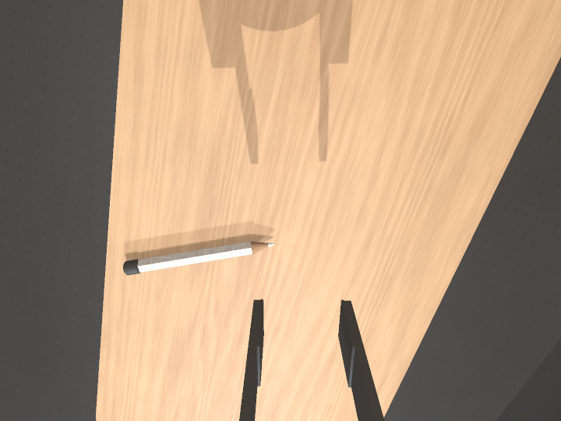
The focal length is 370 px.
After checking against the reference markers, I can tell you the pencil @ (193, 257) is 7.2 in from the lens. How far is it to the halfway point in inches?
3.6 in.

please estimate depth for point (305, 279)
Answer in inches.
Around 7.8 in.

